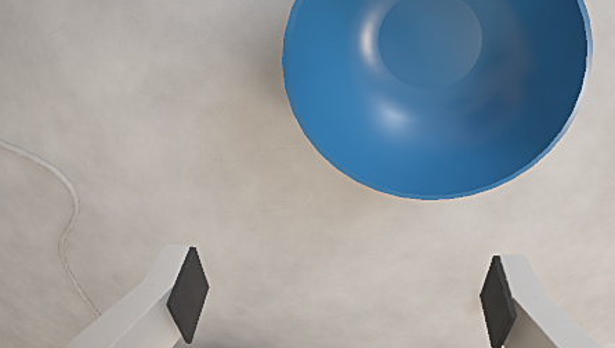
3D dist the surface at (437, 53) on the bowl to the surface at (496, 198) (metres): 0.12
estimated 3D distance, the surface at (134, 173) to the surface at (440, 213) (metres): 0.22
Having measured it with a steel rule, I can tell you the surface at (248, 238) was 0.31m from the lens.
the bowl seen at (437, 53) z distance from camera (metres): 0.21
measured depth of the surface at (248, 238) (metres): 0.31
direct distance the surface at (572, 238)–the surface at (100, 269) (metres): 0.42
